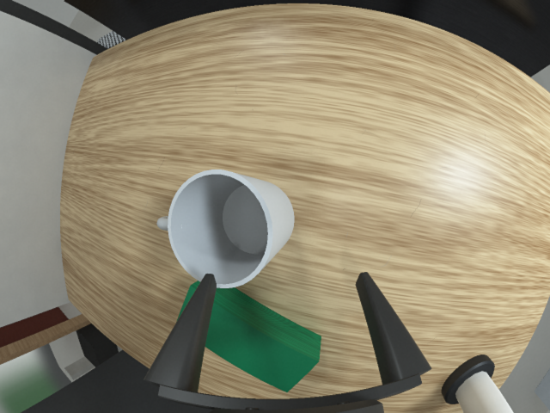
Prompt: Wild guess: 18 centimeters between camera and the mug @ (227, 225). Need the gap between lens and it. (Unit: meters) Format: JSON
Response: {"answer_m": 0.226}

